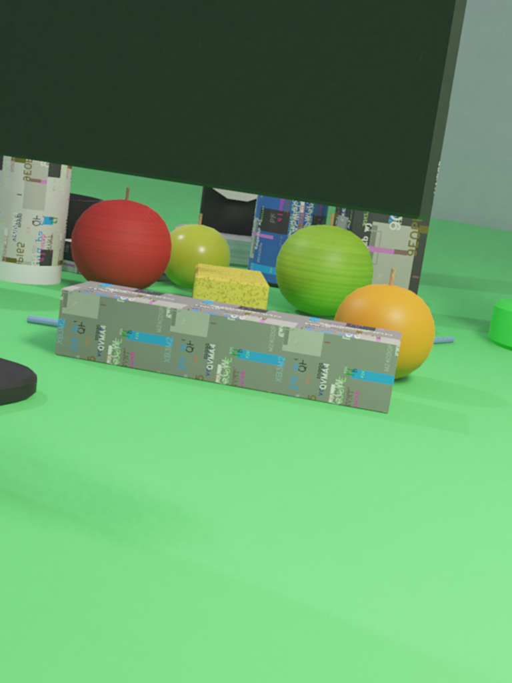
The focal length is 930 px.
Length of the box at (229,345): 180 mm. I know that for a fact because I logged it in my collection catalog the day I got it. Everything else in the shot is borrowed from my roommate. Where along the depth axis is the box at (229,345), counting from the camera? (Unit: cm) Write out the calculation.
Real size ≈ 18.0 cm (as stated)
Opposite edges: (58, 316), (394, 373)
Size in pixels = √((394 - 58)² + (373 - 316)²) = 341 px
Distance = focal length · real size / size in pixels = 930 · 18.0 / 341 = 49.1 cm
